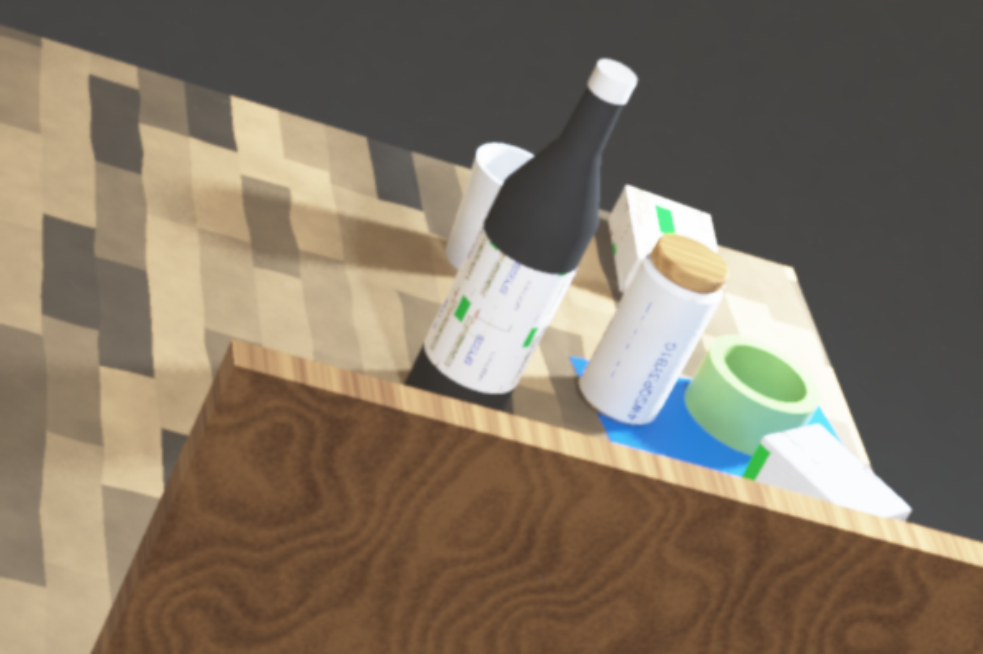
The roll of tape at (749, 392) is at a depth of 2.22 metres.
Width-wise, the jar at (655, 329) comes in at 0.06 metres.
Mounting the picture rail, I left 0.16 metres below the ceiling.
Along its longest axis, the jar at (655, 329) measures 0.16 metres.
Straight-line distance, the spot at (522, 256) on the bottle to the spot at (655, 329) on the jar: 0.18 metres.
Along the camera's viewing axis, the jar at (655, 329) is 2.14 metres out.
